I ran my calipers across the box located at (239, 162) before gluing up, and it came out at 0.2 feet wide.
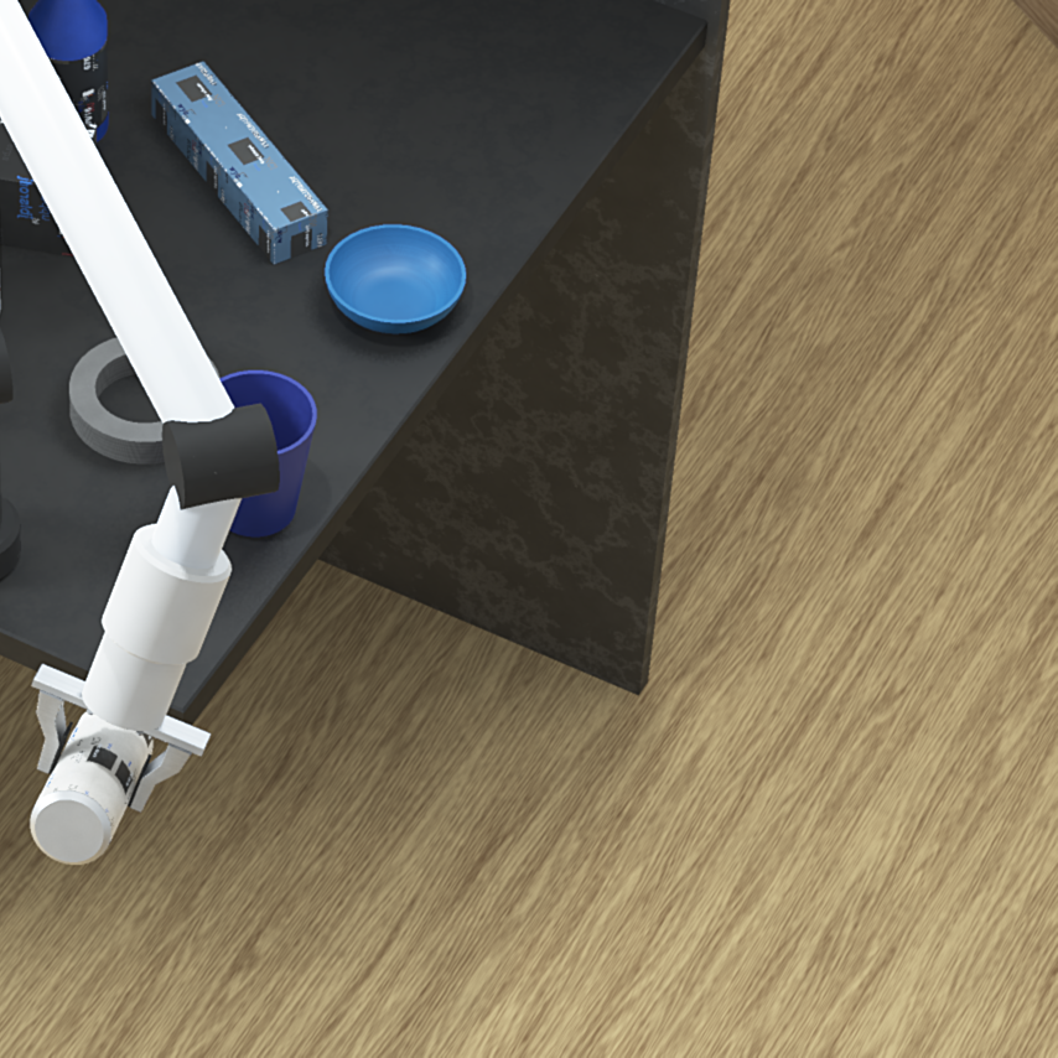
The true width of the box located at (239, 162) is 0.2 feet.
